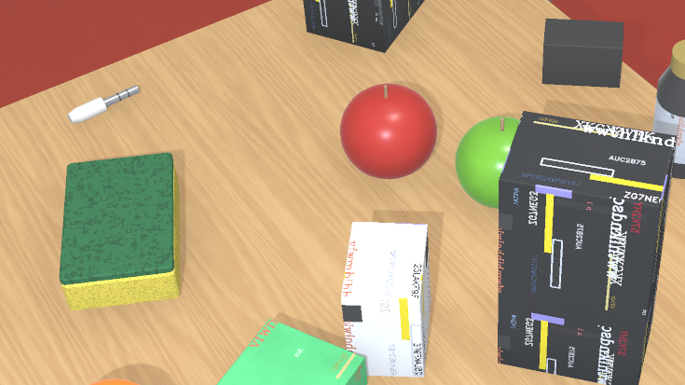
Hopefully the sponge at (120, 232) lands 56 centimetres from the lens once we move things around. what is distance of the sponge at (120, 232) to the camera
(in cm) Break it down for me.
Actual span ≈ 7.7 cm
Endpoints: (62, 233), (178, 229)
Span in the image = sqrt((178 - 62)^2 + (233 - 229)^2) = 116 px
Focal length ≈ 1370 px
Depth = focal length * actual span / span in the image = 1370 * 7.7 / 116 = 90.9 cm
